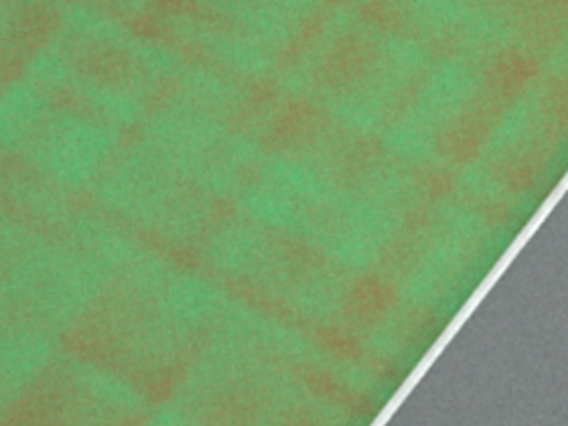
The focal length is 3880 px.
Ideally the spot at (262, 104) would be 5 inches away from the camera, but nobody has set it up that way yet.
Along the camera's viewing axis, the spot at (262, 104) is 20 inches out.
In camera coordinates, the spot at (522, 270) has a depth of 19 inches.
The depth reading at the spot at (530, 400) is 19 inches.
